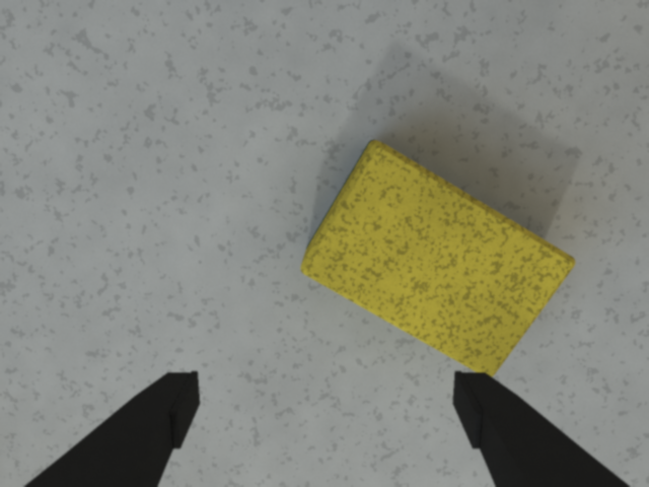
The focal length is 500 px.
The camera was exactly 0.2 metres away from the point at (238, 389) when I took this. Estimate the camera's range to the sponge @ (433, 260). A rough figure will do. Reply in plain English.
Measured from the camera, the sponge @ (433, 260) is 0.16 metres away.
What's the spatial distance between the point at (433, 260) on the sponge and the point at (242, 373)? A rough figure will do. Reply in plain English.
Between the point at (433, 260) on the sponge and the point at (242, 373), the distance is 0.09 metres.
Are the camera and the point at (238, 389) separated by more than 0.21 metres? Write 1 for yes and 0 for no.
0
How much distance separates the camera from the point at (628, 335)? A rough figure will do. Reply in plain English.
The camera is separated from the point at (628, 335) by 0.19 metres.
